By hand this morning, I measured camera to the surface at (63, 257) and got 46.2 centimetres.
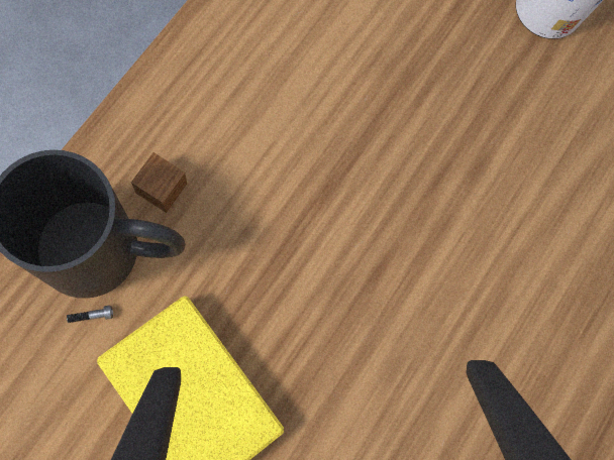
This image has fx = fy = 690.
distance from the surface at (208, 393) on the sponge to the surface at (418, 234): 18.6 centimetres
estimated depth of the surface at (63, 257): 46.2 centimetres
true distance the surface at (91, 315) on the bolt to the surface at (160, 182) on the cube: 10 centimetres
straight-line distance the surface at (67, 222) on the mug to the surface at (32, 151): 96.2 centimetres
